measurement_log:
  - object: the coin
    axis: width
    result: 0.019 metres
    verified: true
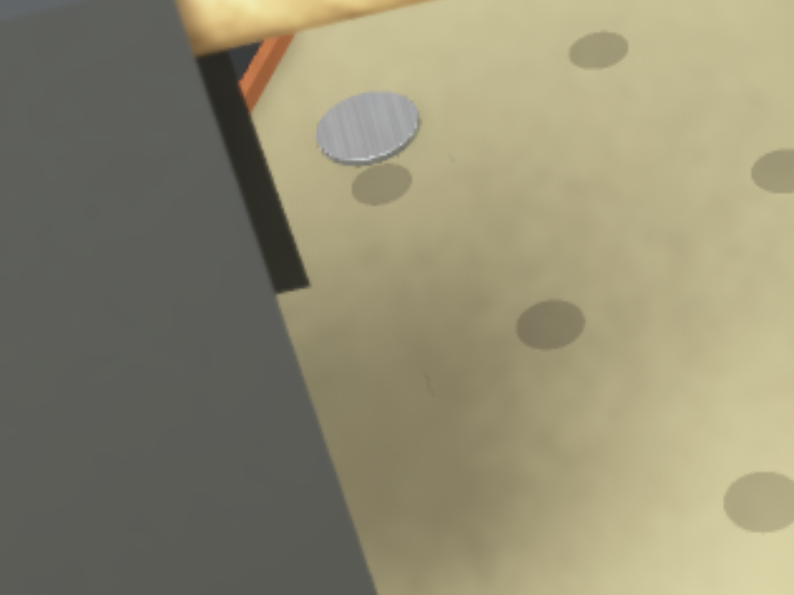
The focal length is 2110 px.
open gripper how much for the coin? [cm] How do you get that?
Actual span ≈ 1.9 cm (your figure)
There's nothing to calculate: the width is 1.9 cm.
